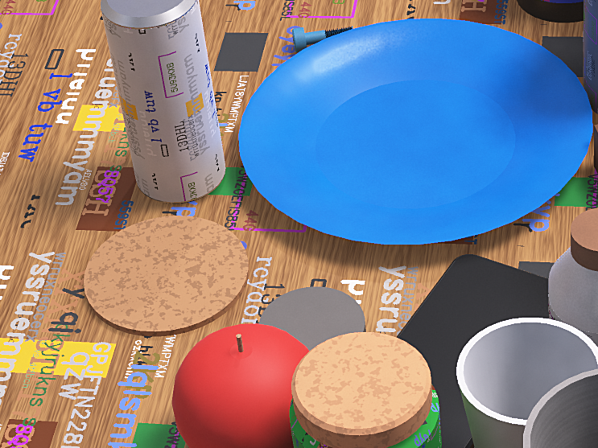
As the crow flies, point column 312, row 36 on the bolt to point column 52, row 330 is 27.4 cm.
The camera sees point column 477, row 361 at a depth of 88.6 cm.
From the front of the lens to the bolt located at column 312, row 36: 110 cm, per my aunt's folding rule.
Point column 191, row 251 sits 98.3 cm from the camera.
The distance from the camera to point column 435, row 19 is 108.9 cm.
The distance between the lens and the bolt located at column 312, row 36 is 110 cm.
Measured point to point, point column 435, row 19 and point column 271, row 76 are 10.3 cm apart.
